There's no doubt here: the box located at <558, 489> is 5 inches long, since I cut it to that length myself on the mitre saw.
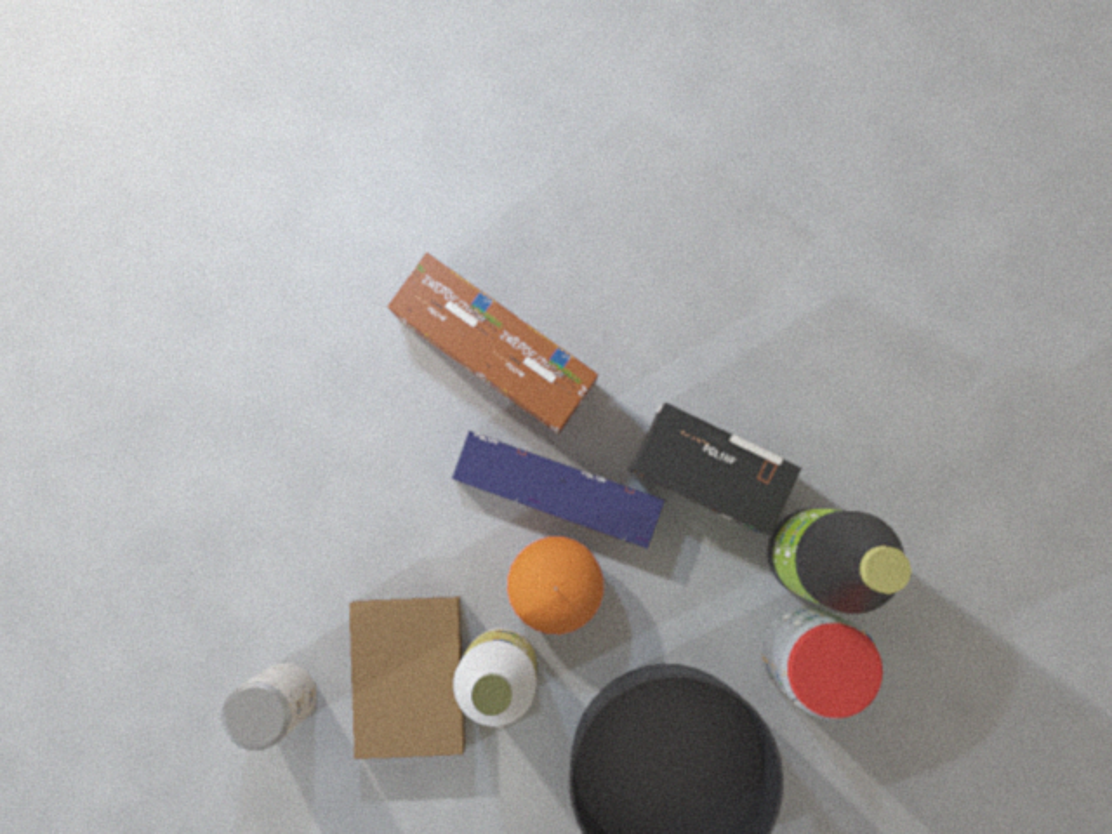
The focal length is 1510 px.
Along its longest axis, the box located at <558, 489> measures 5 inches.
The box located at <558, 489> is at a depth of 36.5 inches.
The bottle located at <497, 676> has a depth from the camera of 31.6 inches.
